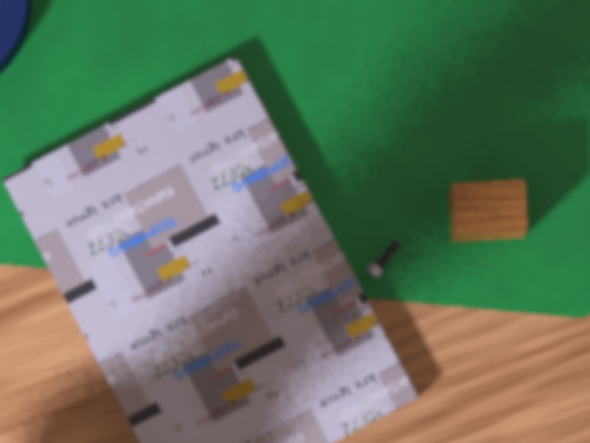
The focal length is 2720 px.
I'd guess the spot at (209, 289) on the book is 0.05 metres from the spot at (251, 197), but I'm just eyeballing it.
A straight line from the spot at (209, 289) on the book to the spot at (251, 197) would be 0.06 metres long.
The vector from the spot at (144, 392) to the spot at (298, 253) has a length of 0.12 metres.
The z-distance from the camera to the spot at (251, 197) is 1.54 metres.
